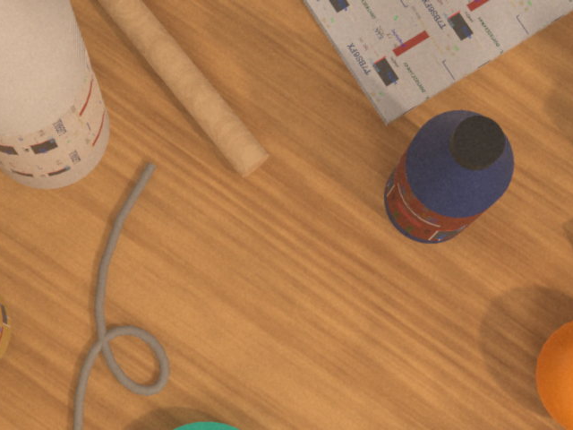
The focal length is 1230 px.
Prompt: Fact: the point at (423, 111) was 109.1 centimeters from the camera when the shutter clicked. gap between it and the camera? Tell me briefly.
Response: That's given as 109.1 centimeters.

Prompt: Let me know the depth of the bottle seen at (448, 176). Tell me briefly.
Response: Depth: 90.1 centimeters.

